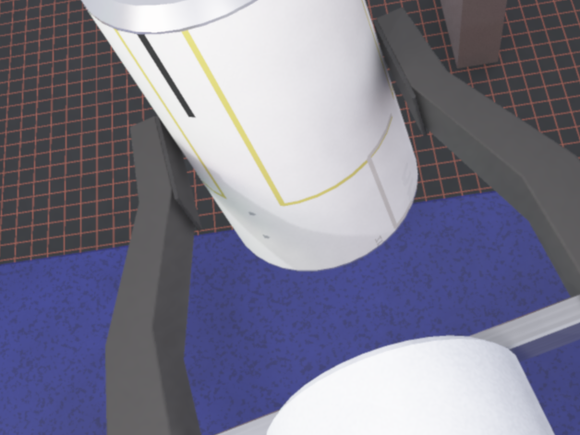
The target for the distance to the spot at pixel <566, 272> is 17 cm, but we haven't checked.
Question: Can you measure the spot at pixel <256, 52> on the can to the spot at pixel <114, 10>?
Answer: About 3.4 cm.

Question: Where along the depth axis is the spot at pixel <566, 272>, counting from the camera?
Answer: About 19.8 cm.

